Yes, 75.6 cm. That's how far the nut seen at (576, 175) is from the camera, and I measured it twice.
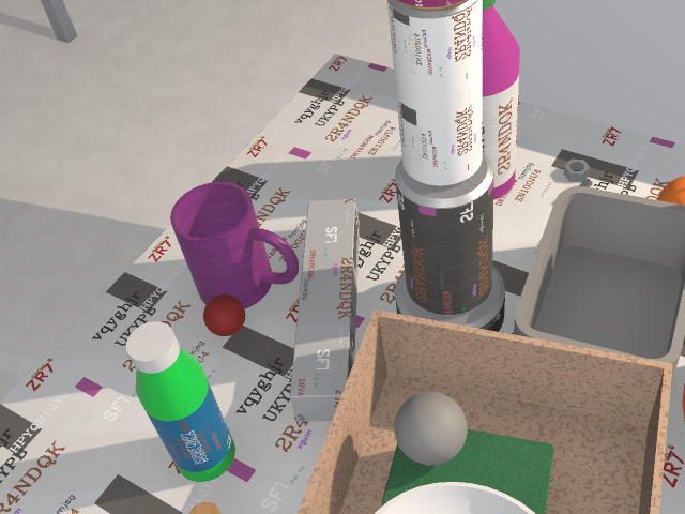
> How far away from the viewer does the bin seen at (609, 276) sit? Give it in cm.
68.2
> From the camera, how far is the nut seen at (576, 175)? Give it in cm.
75.6
